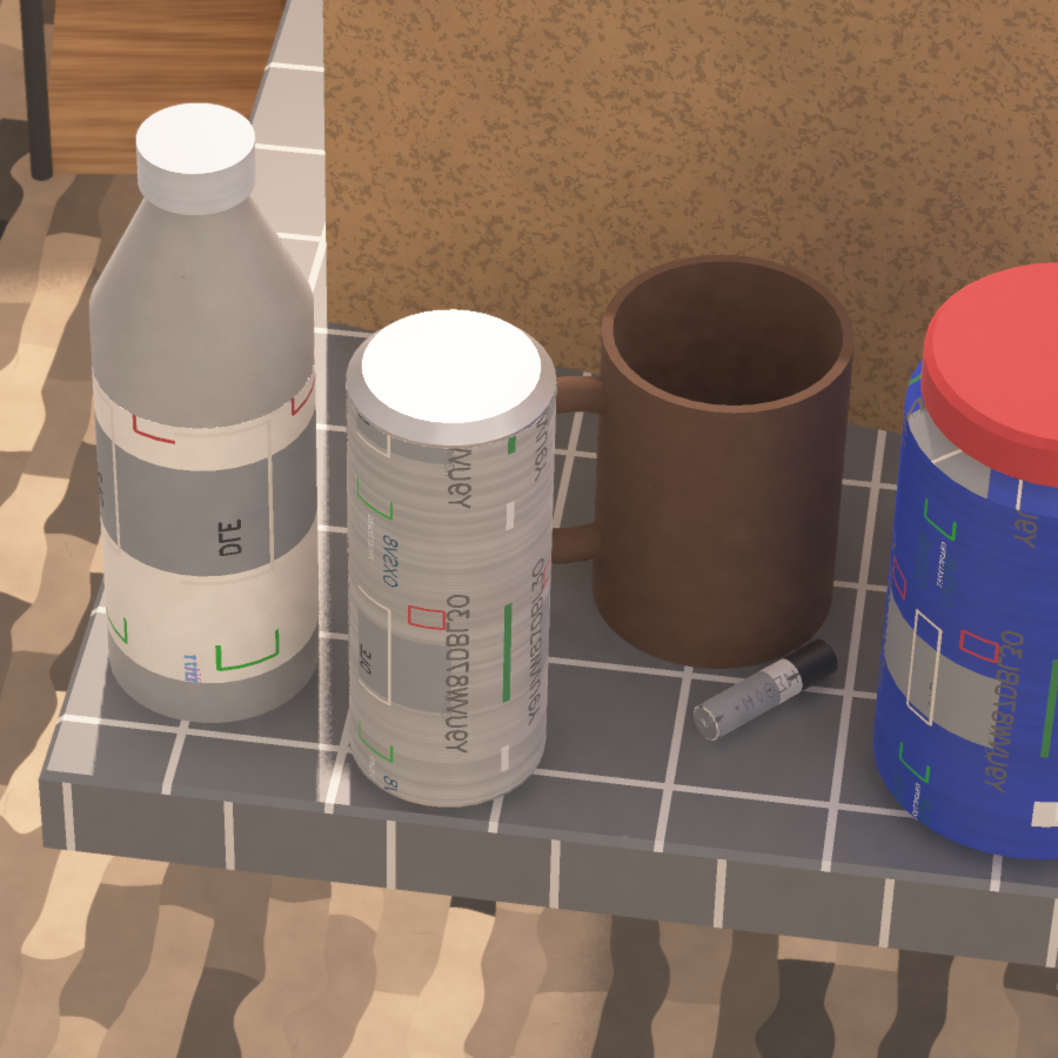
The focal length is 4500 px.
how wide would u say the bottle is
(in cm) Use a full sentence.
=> For the bottle, the width is 5.8 centimetres.
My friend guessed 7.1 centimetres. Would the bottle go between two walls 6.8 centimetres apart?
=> yep
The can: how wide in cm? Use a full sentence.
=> The width across the can works out to 5.2 centimetres.
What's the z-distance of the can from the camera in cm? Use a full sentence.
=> Along the camera's viewing axis, the can is 113.9 centimetres out.
